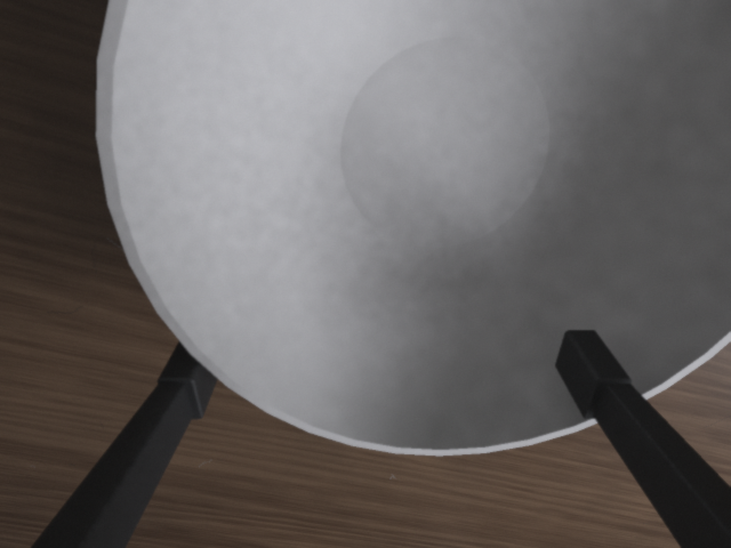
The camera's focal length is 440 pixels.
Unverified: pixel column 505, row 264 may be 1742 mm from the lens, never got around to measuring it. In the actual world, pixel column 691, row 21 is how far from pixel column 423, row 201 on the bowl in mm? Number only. 86
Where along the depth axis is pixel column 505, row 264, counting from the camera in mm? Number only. 167
